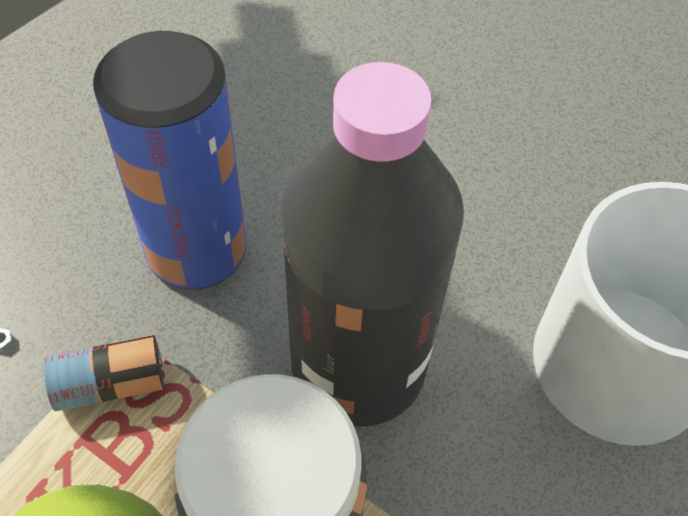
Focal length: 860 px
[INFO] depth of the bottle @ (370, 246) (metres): 0.29
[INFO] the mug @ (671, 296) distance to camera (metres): 0.432
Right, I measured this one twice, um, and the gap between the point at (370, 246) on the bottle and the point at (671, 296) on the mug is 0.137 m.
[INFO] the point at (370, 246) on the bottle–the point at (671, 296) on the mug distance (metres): 0.137
